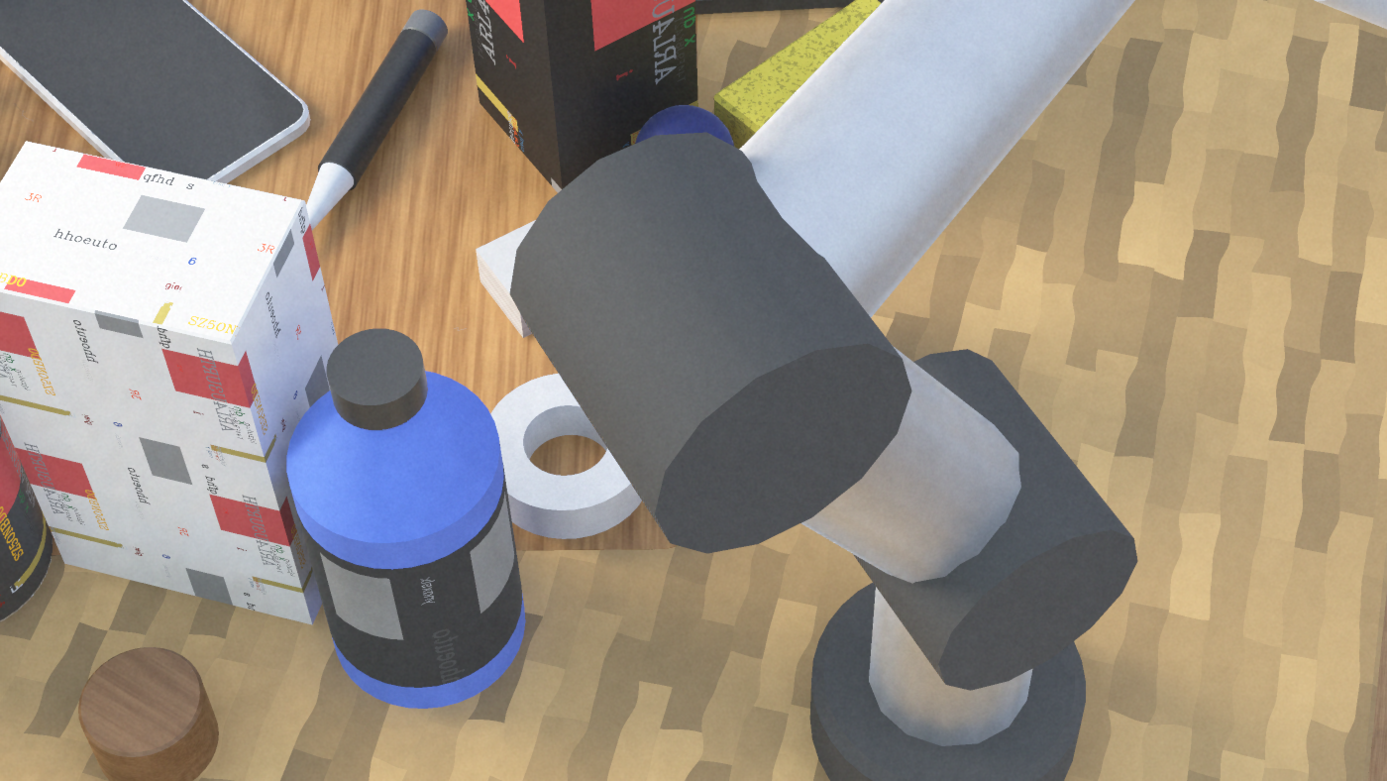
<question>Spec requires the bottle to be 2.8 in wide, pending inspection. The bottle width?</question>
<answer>2.6 in.</answer>
